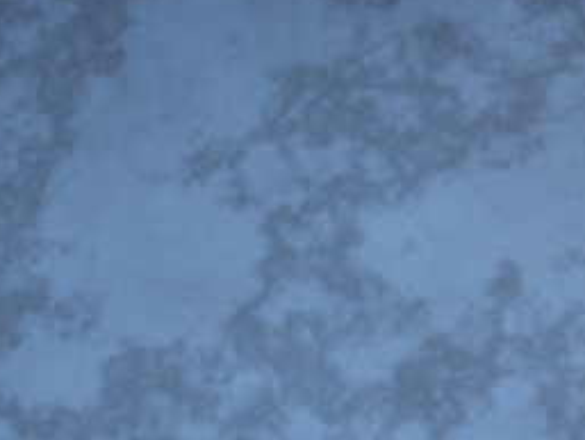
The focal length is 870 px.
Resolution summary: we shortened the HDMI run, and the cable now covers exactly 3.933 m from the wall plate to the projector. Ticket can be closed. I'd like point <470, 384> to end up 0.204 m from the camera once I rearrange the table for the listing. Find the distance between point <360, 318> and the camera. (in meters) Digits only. 0.267
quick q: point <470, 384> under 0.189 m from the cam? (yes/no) No.
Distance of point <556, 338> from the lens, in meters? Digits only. 0.249
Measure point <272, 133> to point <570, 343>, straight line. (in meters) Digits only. 0.12
